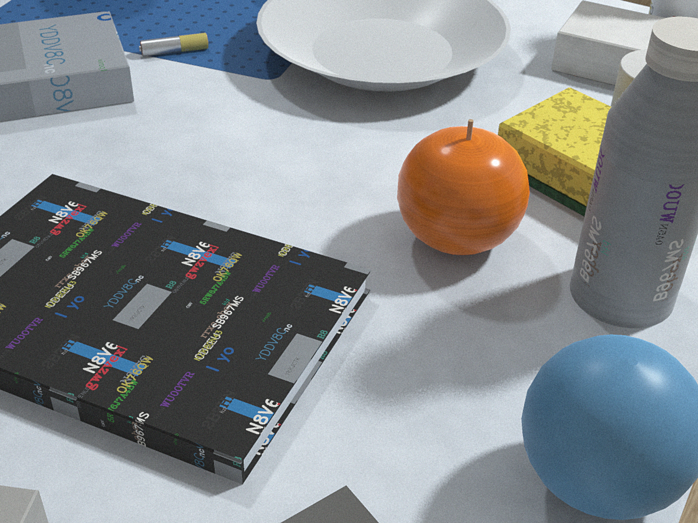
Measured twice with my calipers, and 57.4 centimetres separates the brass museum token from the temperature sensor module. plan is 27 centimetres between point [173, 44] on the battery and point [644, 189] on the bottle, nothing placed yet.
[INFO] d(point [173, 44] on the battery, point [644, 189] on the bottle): 35.5 centimetres
